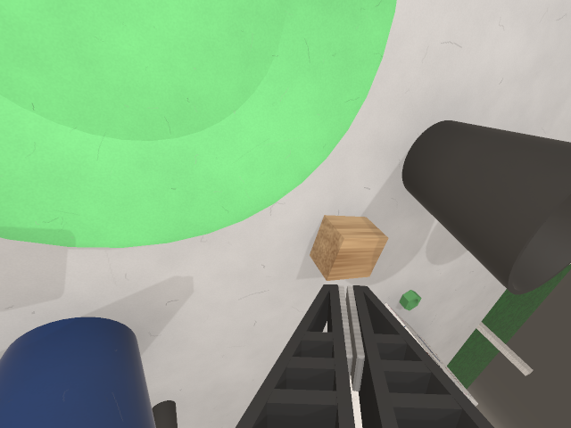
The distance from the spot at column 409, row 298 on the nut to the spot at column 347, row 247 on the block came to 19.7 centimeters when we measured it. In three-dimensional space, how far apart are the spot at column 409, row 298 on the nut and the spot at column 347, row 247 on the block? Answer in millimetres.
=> That's given as 197mm.
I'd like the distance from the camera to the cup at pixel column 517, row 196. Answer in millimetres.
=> It's 158mm away.
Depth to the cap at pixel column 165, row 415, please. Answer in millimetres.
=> The camera is 294mm from the cap at pixel column 165, row 415.
